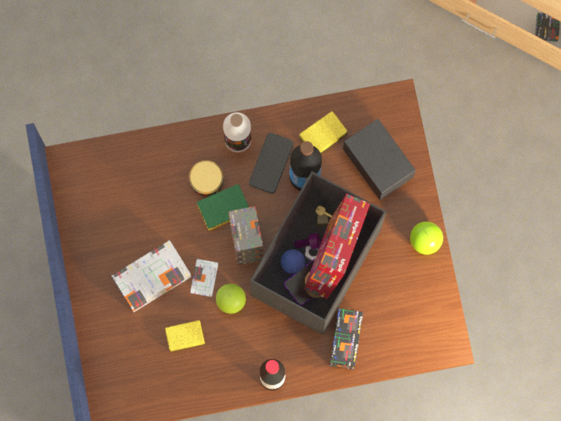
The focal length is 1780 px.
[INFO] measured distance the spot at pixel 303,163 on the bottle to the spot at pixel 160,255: 1.4 feet
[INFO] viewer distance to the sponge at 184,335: 14.2 feet
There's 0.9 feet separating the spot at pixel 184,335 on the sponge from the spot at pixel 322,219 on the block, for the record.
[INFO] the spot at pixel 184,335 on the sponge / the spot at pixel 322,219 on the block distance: 0.9 feet
